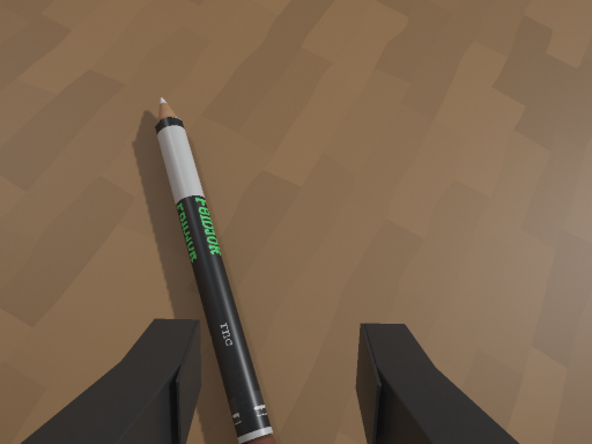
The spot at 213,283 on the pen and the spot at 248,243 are 23 millimetres apart.
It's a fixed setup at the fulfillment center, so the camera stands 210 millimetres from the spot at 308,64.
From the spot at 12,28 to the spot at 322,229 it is 134 millimetres.
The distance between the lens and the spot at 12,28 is 196 millimetres.
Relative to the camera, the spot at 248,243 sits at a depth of 173 millimetres.
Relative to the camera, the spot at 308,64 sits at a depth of 210 millimetres.
